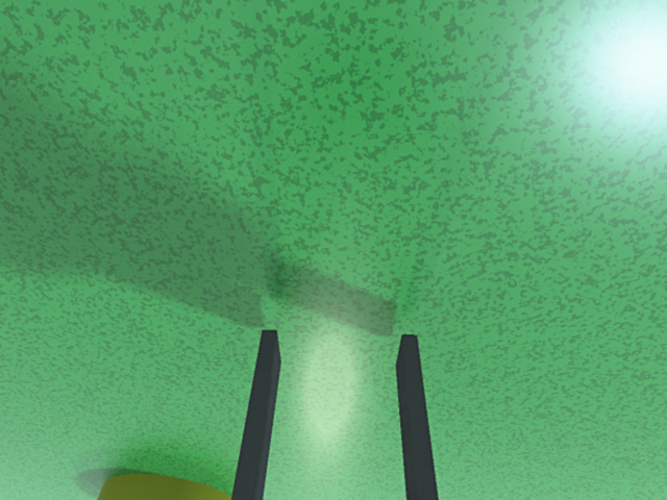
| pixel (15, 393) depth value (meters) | 0.158 |
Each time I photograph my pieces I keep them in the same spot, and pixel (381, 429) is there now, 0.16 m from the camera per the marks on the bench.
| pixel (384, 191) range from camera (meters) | 0.087 |
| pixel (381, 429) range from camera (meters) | 0.16 |
